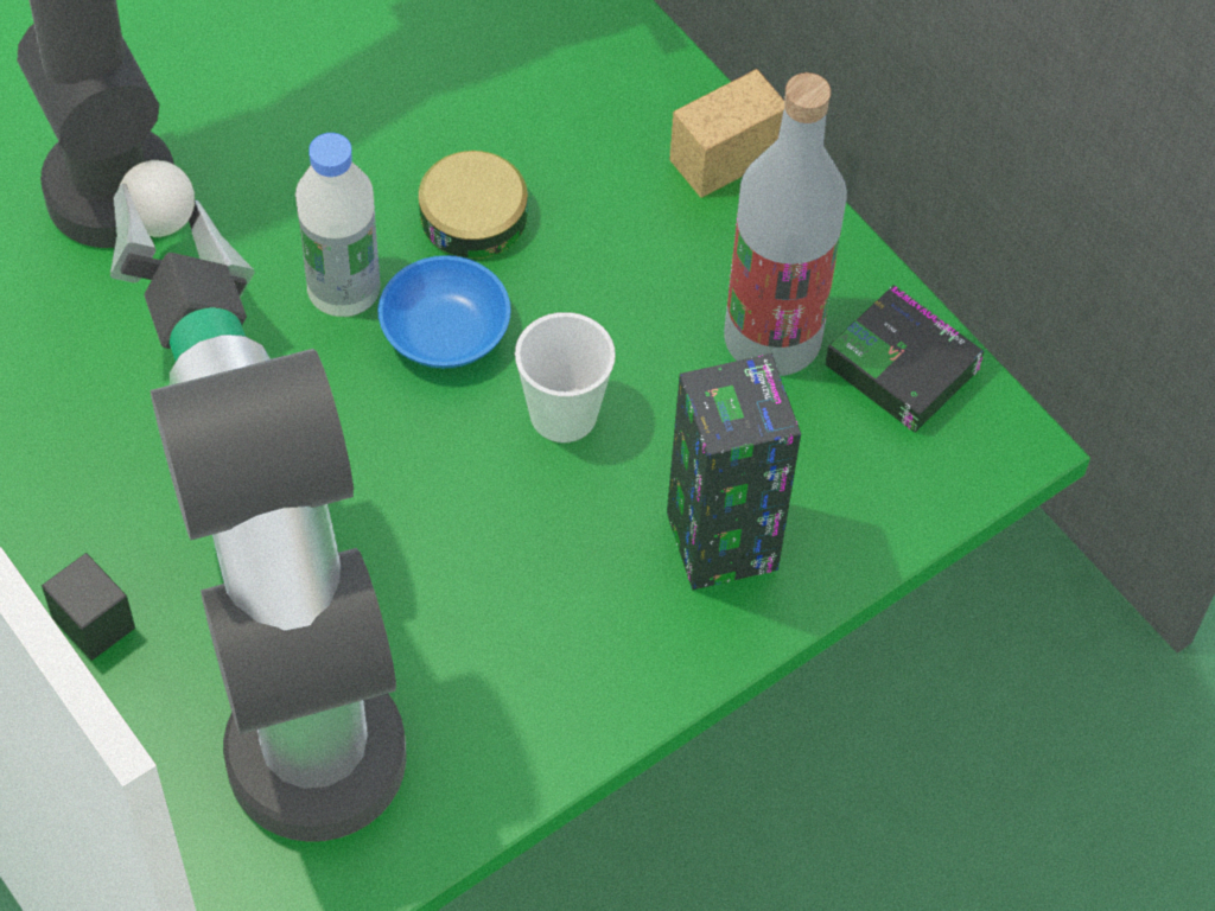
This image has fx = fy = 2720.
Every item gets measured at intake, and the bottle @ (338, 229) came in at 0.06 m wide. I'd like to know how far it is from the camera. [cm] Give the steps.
True span = 6.0 cm (as stated)
Edge pixels: (300, 227), (373, 221)
Span in pixels = √((373 - 300)² + (227 - 221)²) = 73 px
Distance = focal length · true span / span in pixels = 2720 · 6.0 / 73 = 223.6 cm
